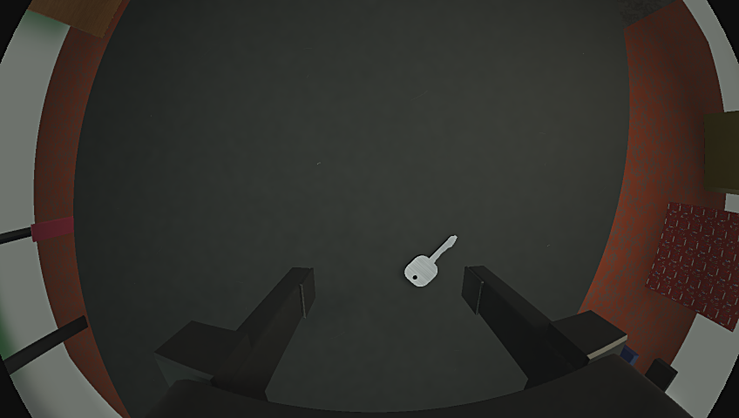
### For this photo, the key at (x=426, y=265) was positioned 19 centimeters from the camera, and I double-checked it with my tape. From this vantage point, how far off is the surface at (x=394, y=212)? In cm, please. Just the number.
19

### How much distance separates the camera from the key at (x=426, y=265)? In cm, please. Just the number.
19

